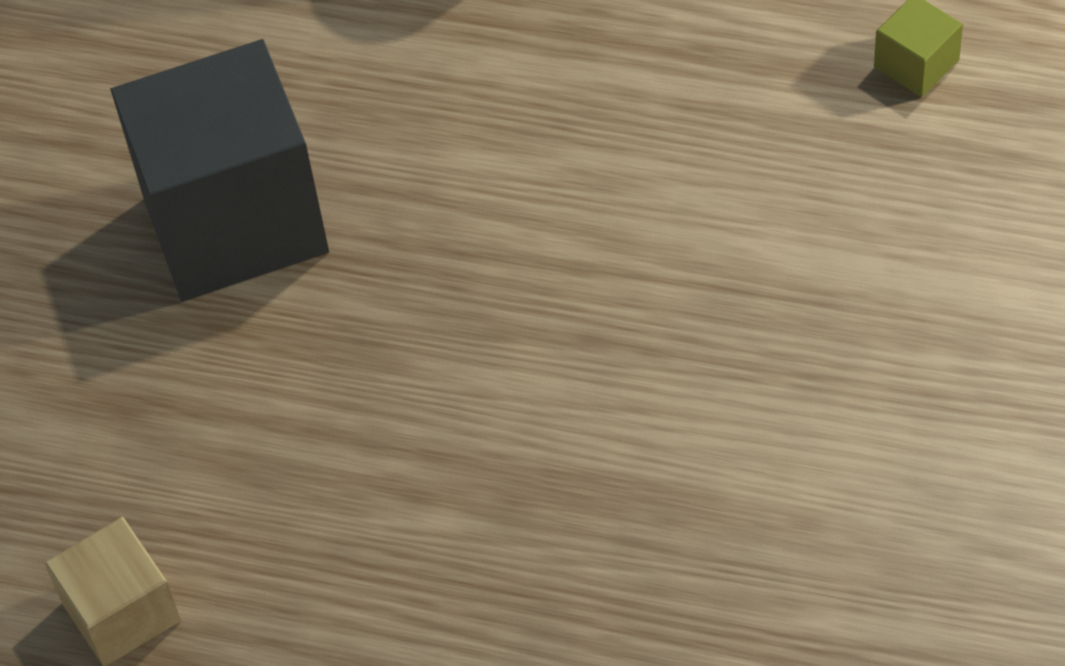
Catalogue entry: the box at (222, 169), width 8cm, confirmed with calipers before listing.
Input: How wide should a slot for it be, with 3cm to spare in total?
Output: 11cm
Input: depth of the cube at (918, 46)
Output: About 144cm
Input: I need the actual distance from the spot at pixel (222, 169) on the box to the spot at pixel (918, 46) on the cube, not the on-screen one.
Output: About 36cm
